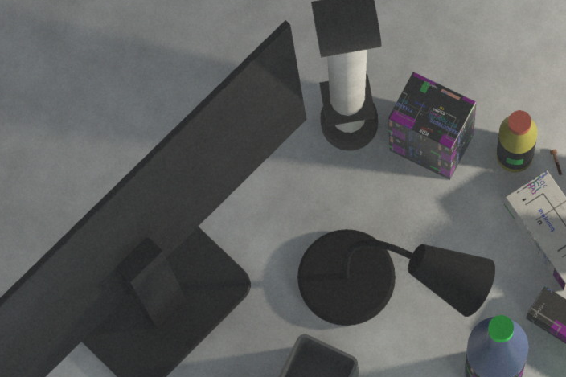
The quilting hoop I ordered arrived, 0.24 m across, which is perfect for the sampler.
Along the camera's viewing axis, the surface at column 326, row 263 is 2.88 m out.
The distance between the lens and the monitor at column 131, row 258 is 2.63 m.
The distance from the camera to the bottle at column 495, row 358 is 2.63 m.
